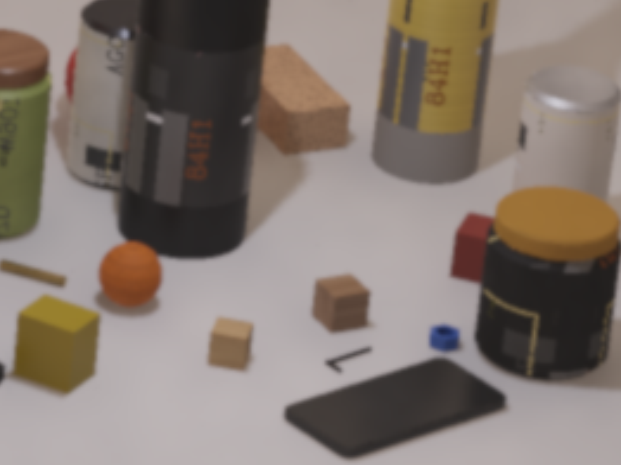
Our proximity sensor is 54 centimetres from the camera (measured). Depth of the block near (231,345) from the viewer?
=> about 390 centimetres
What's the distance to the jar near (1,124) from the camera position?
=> about 400 centimetres
